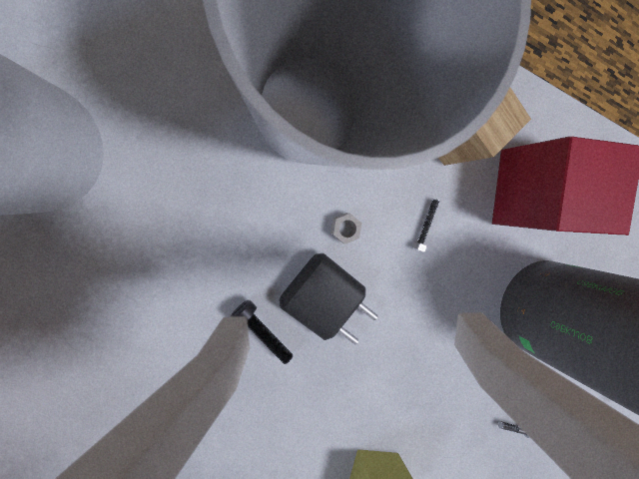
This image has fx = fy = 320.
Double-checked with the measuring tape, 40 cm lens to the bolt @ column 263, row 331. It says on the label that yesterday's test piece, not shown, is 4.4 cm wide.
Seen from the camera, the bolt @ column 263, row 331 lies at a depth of 40 cm.
